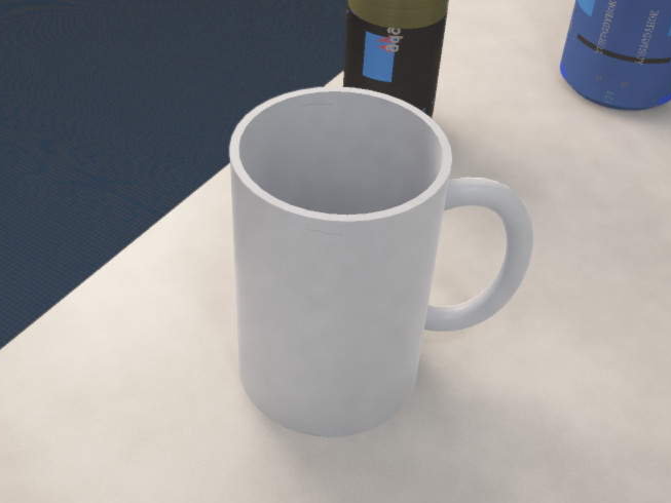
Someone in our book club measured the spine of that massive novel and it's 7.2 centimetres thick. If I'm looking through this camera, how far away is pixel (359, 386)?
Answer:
32.4 centimetres
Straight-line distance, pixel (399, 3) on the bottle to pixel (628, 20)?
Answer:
14 centimetres
